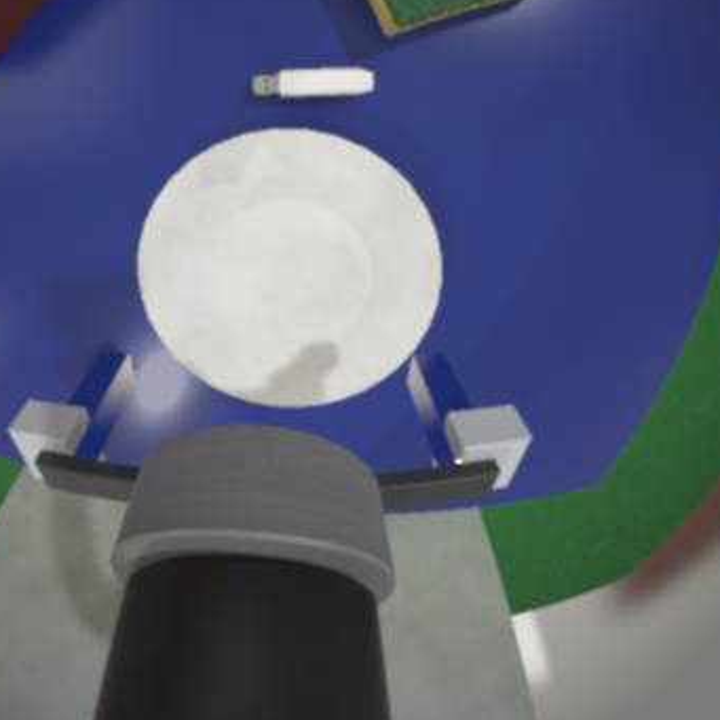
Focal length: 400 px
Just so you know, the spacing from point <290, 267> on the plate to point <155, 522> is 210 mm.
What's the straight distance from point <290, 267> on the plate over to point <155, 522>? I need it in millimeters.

210 mm

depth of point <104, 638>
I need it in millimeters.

529 mm

